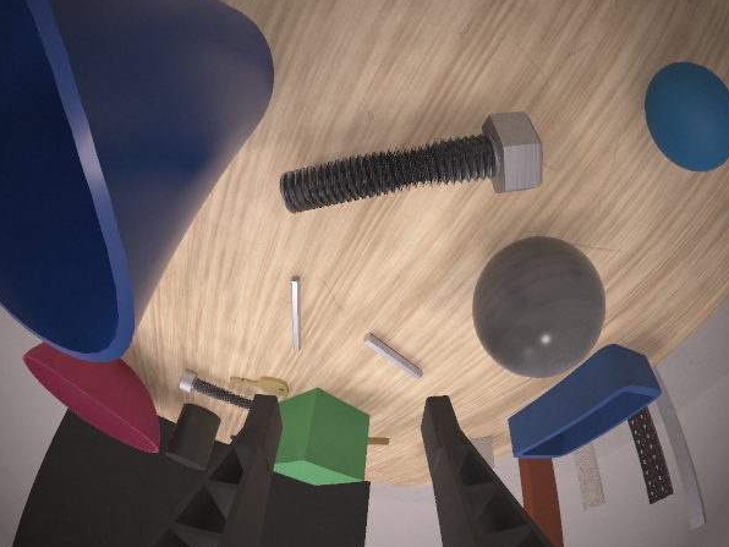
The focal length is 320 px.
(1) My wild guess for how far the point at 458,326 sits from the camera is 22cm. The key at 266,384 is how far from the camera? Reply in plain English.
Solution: The distance between the lens and the key at 266,384 is 22.1cm.
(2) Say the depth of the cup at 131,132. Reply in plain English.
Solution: The z-distance from the camera to the cup at 131,132 is 2.6cm.
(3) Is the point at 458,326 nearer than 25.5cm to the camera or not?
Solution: yes
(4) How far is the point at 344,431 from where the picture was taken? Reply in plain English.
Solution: The camera depth at the point at 344,431 is 21.6cm.
